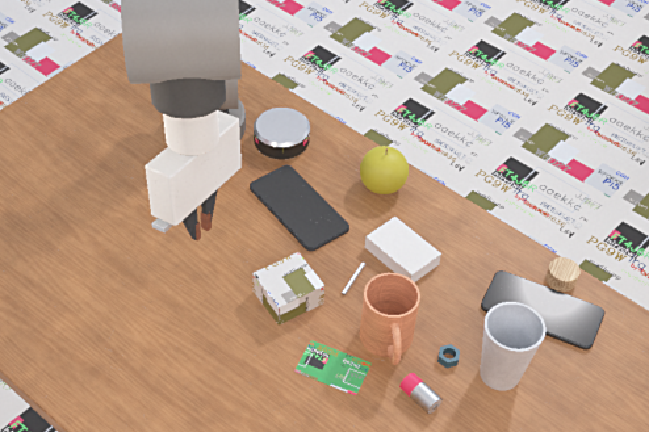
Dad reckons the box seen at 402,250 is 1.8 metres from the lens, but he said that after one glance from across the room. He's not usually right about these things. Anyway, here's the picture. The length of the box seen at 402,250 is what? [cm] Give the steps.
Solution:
Distance from the camera ≈ 142.1 cm
Opposite edges: (377, 229), (427, 271)
Apparent size = sqrt((427 - 377)^2 + (271 - 229)^2) = 65 px
Focal length ≈ 1030 px
Real size = distance from the camera * apparent size / focal length = 142.1 * 65 / 1030 = 9.0 cm
